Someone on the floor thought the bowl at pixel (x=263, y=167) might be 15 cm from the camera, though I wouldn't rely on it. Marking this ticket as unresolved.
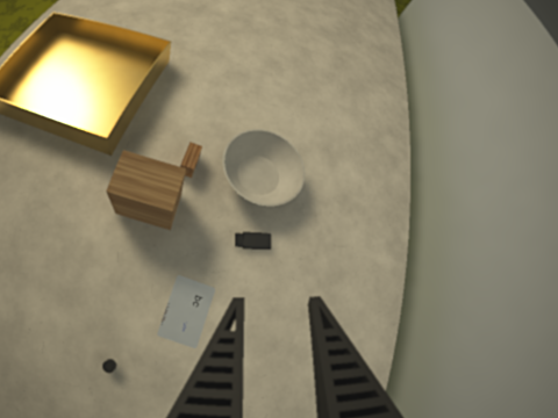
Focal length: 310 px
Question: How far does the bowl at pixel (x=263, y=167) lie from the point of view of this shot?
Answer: Somewhere near 48.1 cm.

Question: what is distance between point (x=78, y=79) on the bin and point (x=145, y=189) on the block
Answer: 29 cm

